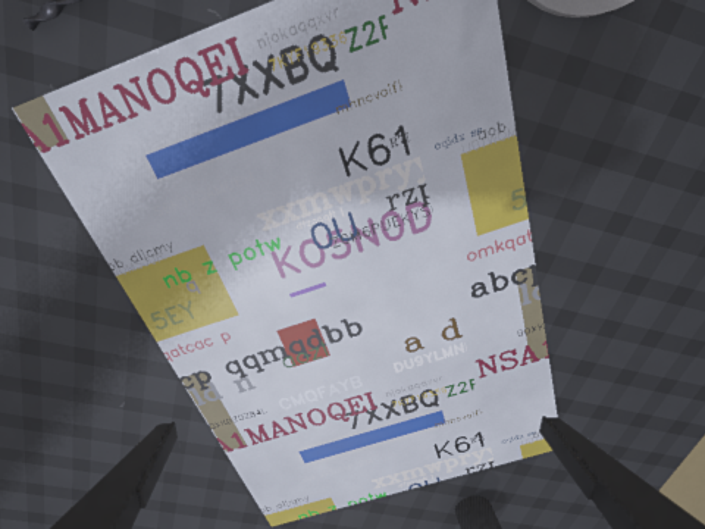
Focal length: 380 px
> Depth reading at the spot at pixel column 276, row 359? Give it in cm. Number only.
21.8
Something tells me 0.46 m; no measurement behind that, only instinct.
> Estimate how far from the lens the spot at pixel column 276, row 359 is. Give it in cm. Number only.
21.8
